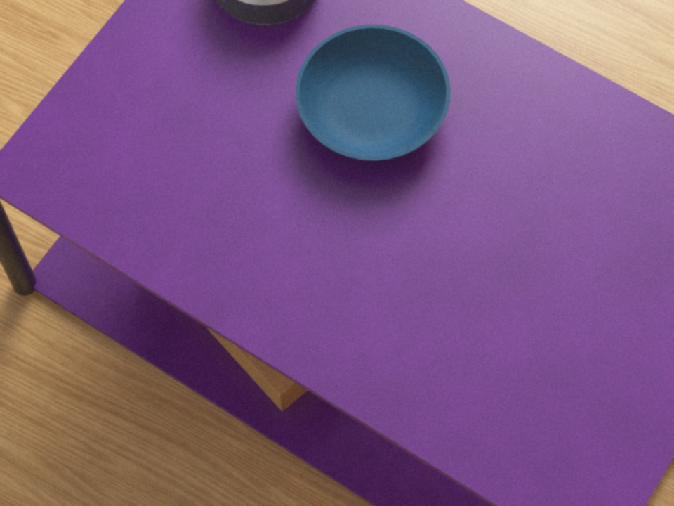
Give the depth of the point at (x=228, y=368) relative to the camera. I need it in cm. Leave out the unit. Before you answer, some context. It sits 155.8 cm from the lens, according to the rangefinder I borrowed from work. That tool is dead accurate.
155.8
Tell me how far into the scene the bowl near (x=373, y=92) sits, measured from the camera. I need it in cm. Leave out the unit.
142
